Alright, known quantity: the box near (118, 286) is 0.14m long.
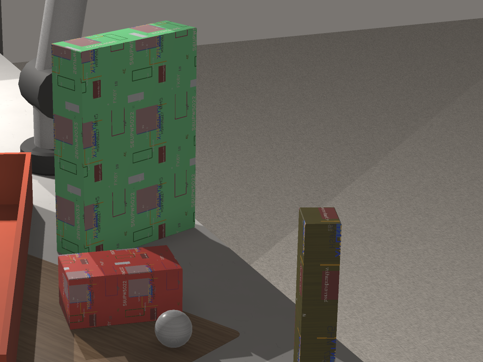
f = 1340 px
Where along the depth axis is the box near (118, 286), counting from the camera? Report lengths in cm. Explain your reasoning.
Physical size = 14.0 cm (given)
Opposite edges: (59, 292), (182, 281)
Size in pixels = sqrt((182 - 59)^2 + (292 - 281)^2) = 123 px
Distance = focal length * physical size / size in pixels = 1340 * 14.0 / 123 = 152.5 cm
